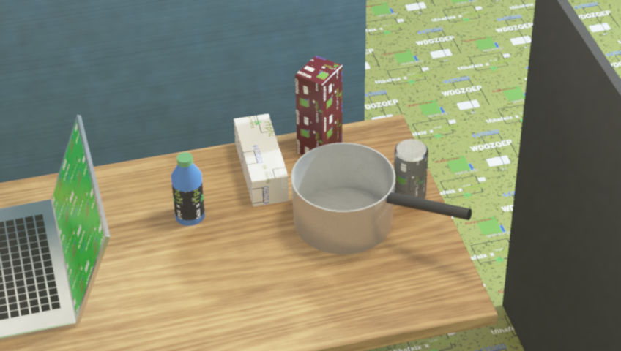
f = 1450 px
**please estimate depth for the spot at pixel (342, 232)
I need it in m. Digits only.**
2.74

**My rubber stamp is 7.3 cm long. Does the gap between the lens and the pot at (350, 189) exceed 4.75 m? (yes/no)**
No

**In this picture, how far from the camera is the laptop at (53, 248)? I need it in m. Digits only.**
2.79

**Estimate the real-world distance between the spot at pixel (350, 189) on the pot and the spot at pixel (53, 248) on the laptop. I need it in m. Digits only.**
0.6

